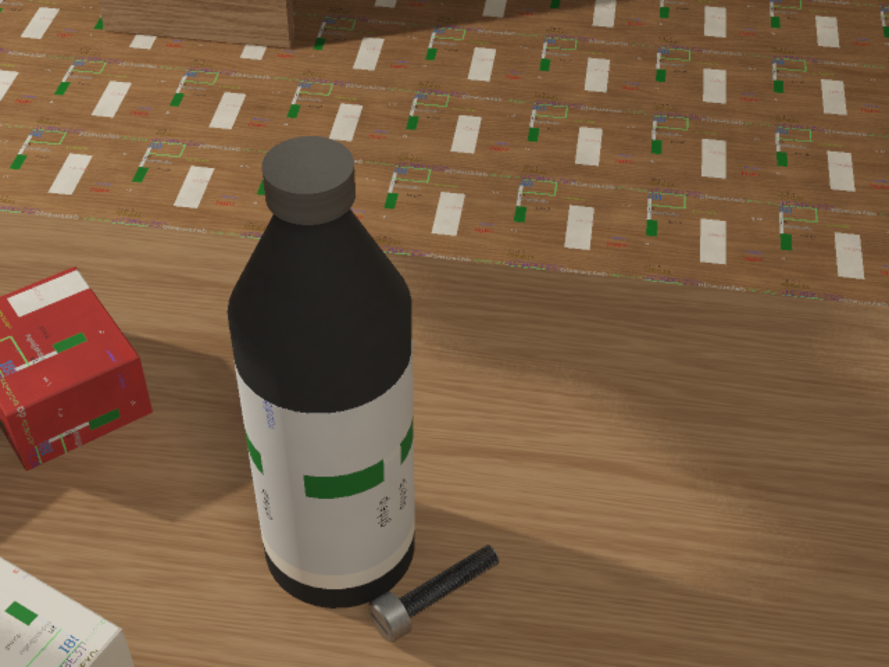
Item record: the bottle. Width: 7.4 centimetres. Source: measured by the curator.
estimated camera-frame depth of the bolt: 63.5 centimetres
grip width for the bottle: 7.4 centimetres
